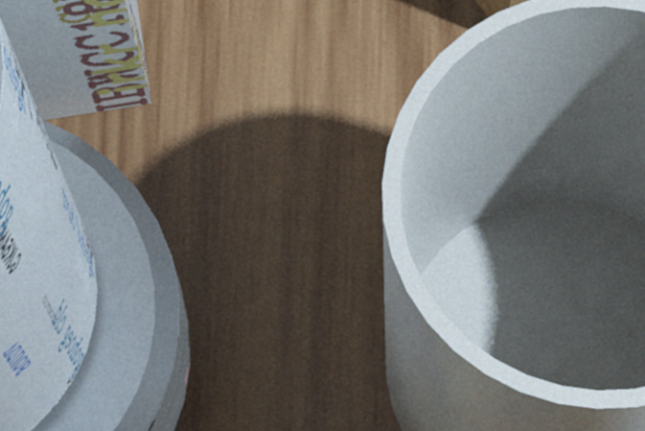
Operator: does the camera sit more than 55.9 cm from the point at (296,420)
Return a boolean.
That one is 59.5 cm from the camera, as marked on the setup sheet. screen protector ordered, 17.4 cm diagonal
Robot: True
